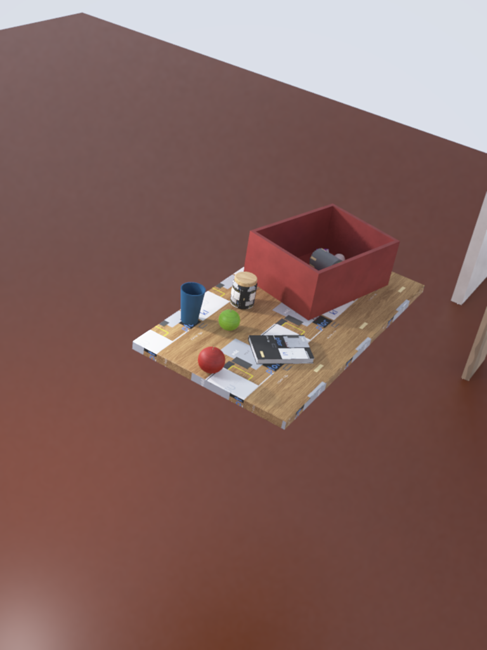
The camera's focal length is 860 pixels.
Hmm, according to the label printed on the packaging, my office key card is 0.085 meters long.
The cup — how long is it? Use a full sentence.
Along its longest axis, the cup measures 0.12 meters.

